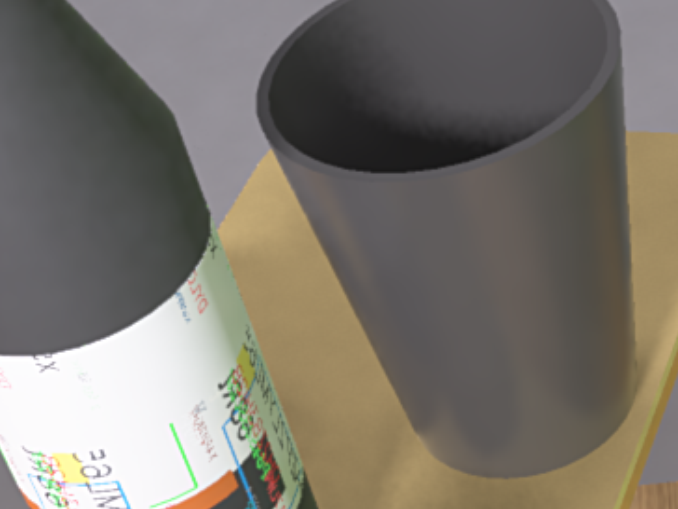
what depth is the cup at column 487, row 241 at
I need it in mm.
457
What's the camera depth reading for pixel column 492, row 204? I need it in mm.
450
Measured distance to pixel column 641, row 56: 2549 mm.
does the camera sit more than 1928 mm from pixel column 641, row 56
Yes
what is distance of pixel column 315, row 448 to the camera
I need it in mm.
593
